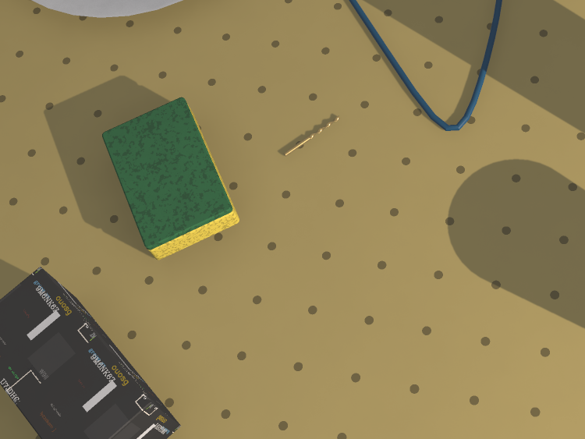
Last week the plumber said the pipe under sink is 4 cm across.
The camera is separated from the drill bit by 89 cm.
